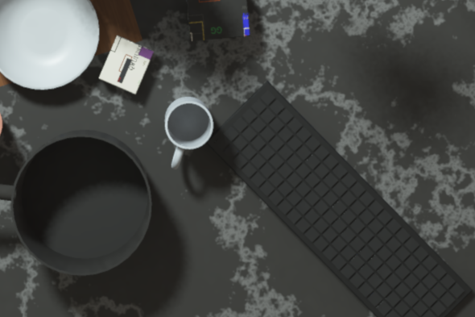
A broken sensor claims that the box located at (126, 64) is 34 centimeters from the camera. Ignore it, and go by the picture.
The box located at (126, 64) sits 243 centimeters from the camera.
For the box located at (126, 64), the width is 6 centimeters.
